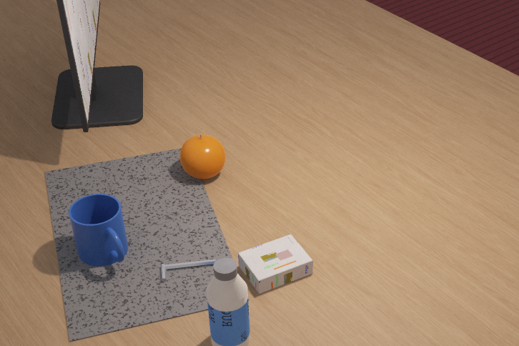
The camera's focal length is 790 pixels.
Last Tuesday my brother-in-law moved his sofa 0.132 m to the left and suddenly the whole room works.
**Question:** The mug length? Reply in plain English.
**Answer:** Approximately 0.111 m.

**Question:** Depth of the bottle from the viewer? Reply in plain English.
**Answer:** Around 1.014 m.

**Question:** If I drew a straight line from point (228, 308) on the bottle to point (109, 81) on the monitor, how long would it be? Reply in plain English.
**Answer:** 0.776 m or so.

